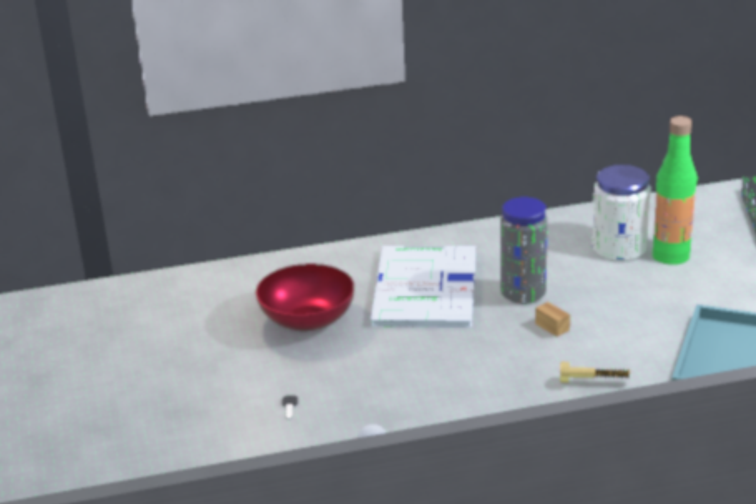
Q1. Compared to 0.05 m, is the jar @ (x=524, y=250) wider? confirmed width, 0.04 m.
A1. no

